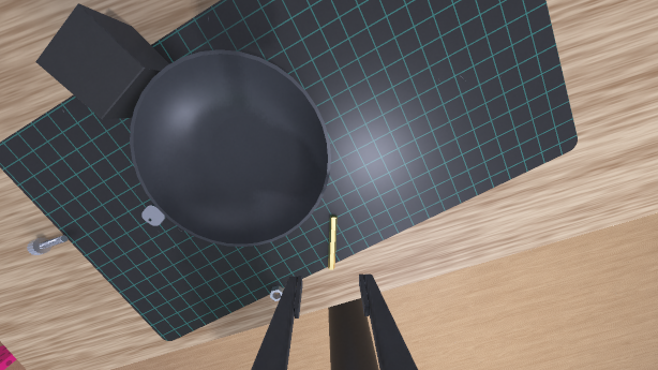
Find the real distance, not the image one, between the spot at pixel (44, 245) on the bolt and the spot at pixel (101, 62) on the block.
about 240 mm
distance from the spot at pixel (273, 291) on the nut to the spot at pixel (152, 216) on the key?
about 170 mm
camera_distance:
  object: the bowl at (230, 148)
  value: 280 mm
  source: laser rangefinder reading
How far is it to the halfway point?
140 mm
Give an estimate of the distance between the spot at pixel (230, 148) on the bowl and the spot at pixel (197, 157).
about 37 mm
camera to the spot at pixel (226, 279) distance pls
about 332 mm
